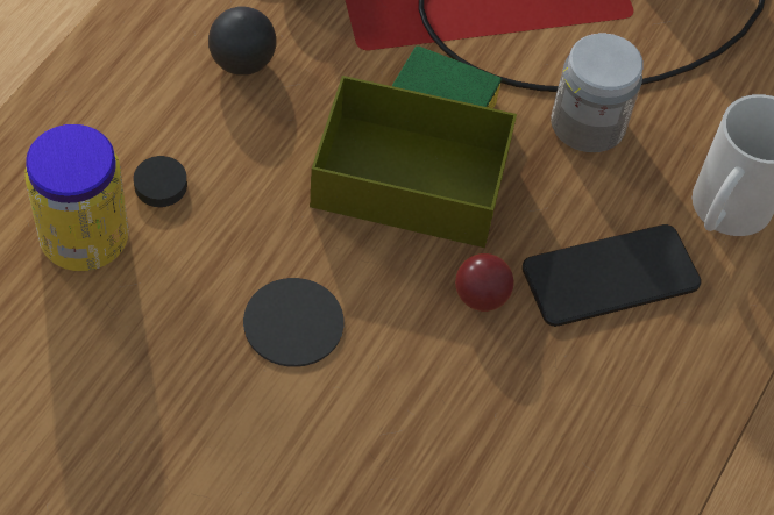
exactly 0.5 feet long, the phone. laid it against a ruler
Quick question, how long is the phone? 0.5 feet.
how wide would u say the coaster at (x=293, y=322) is 0.3 feet.
